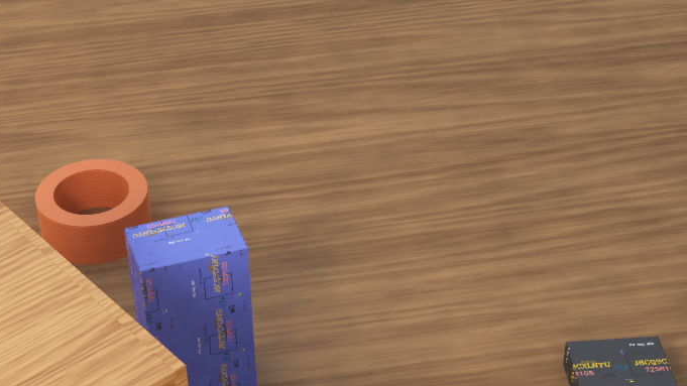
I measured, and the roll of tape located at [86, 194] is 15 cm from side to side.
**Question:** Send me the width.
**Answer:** 15 cm

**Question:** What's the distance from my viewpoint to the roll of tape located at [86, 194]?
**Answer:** 200.2 cm

